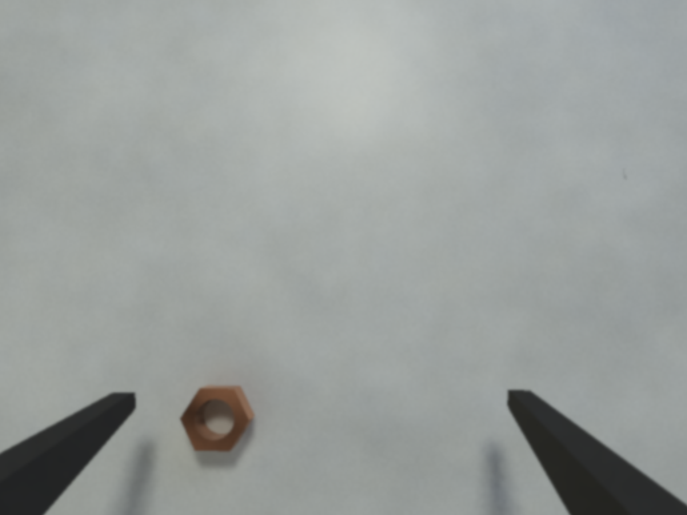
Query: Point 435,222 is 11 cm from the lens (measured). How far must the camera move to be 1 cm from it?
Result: That comes to 10 cm.
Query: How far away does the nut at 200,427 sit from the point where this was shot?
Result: 10 cm from the camera.
